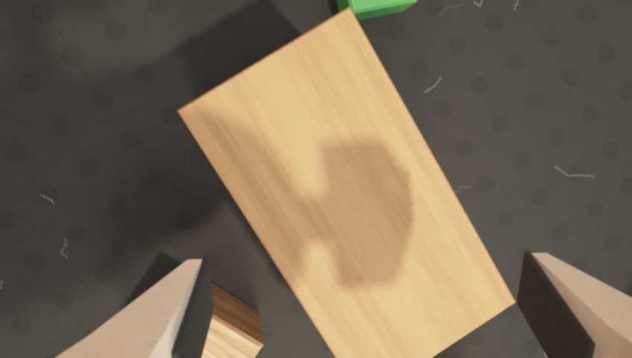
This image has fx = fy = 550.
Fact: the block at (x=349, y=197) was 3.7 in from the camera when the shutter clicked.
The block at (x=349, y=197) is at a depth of 3.7 in.
